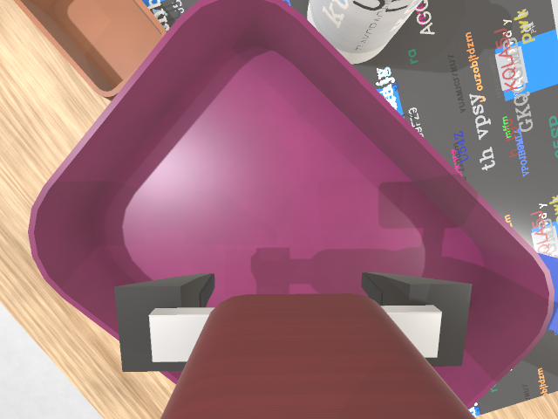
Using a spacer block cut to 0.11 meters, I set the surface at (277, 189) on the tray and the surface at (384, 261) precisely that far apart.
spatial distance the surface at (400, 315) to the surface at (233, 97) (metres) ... 0.177
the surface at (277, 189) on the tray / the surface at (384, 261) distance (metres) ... 0.11
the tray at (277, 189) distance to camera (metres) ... 0.186
